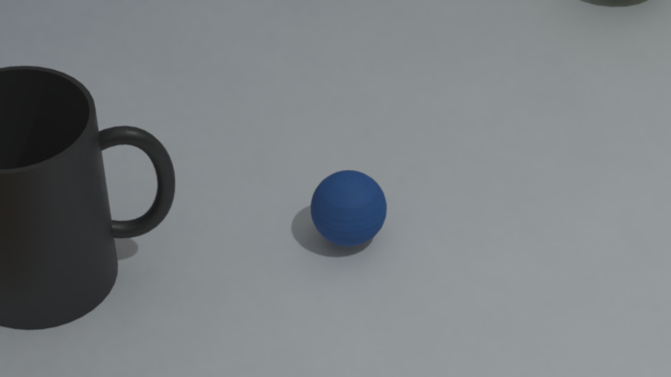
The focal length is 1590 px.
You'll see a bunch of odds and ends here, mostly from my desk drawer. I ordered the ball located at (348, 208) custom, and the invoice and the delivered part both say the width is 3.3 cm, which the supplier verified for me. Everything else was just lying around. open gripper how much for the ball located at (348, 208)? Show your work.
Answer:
Real size = 3.3 cm (as stated)
Answer: 3.3 cm
